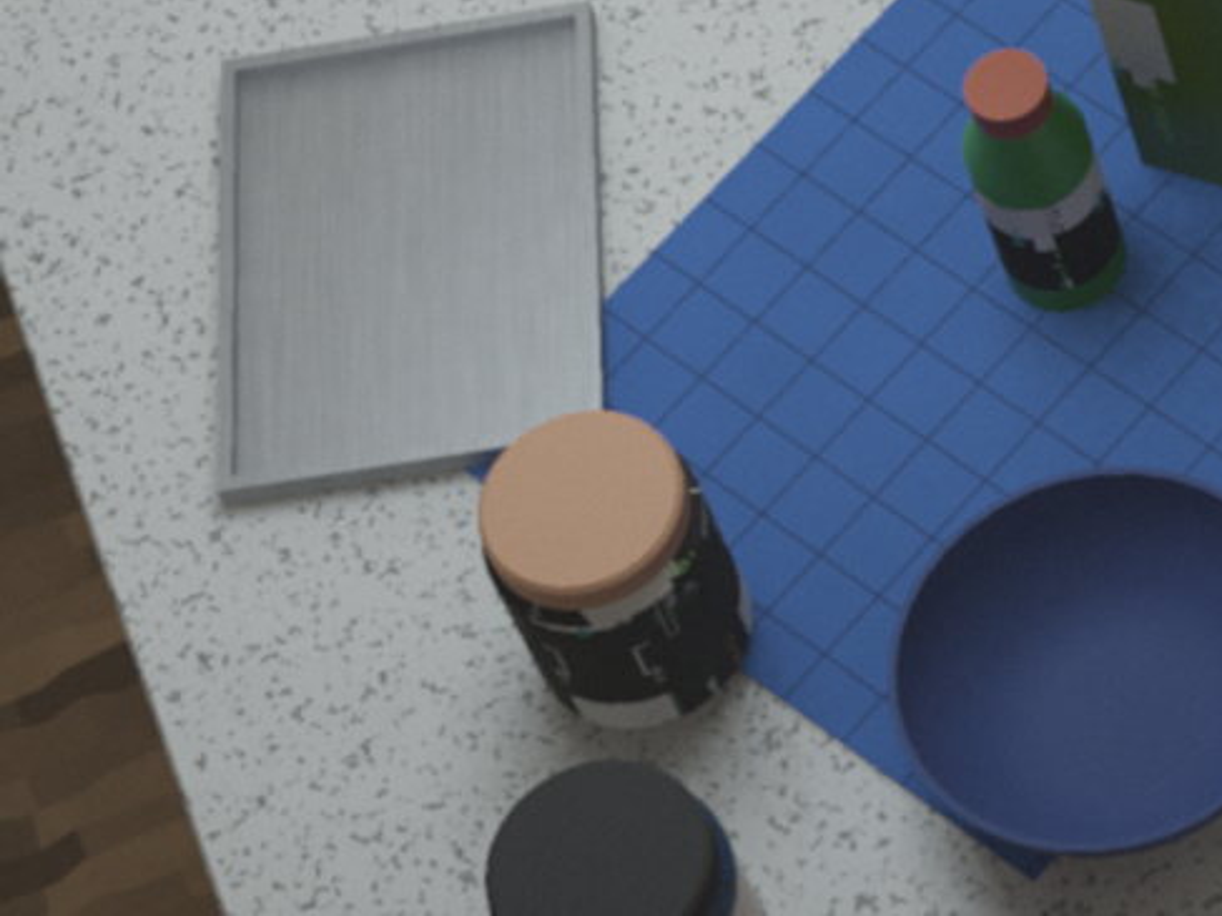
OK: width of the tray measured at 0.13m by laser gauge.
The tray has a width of 0.13m.
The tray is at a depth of 2.08m.
